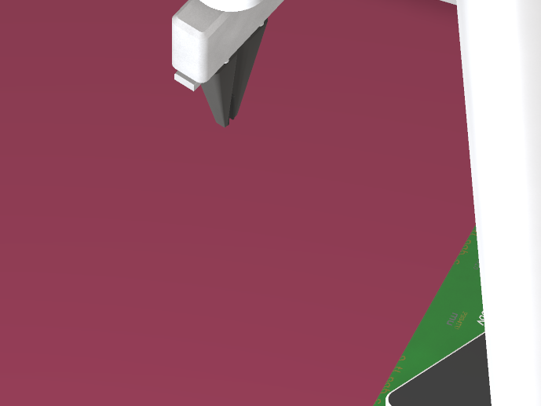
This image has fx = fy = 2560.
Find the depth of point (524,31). 1.107 m
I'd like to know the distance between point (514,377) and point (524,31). 0.212 m
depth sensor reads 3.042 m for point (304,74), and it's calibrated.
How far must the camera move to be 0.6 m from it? 2.442 m
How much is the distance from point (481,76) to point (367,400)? 1.582 m
